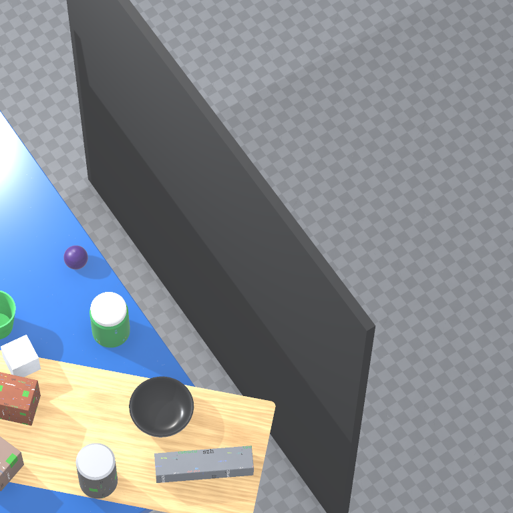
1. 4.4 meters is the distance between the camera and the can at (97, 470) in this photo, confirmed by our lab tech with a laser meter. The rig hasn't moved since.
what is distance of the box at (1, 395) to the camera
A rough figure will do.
4.5 meters
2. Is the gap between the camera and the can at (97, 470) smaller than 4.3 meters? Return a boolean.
false
